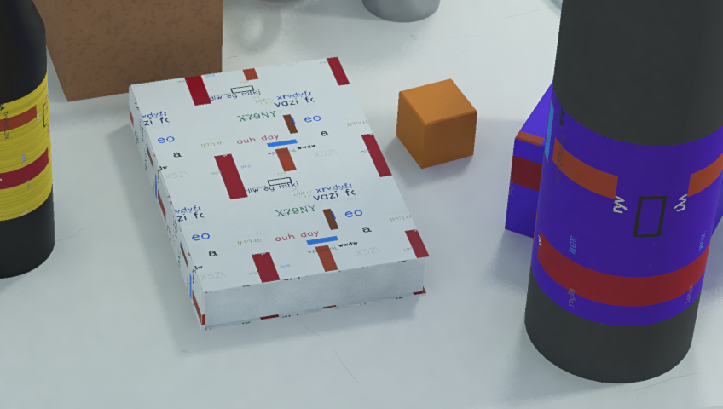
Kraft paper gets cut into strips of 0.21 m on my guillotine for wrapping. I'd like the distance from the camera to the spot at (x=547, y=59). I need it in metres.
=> approx. 1.45 m
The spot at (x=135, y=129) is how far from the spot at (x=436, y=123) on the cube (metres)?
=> approx. 0.17 m
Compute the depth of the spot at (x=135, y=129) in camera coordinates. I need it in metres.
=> approx. 1.37 m
